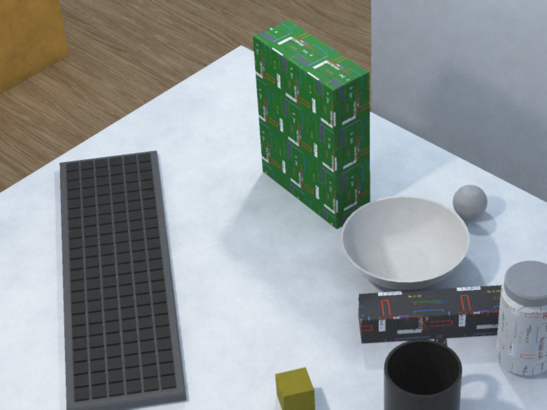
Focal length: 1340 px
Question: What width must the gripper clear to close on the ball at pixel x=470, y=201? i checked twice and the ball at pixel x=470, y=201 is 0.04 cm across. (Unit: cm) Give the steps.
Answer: 0.04 cm can't be right, so I'll go by the picture.
Depth ≈ 164.7 cm
Edge pixels: (452, 201), (487, 201)
Span in pixels = 487 − 452 = 35 px
Actual span = depth × span in pixels ÷ focal length = 164.7 × 35 ÷ 1340 = 4.3 cm
